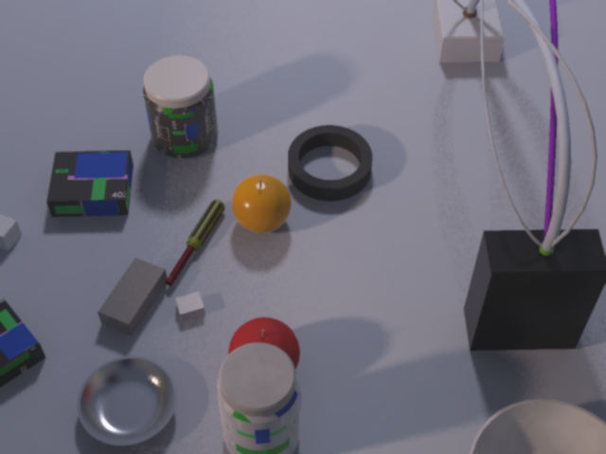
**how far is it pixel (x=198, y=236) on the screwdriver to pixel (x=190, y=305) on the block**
Around 91mm, point to point.

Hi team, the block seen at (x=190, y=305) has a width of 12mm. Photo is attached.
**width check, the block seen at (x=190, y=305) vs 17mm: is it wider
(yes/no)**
no

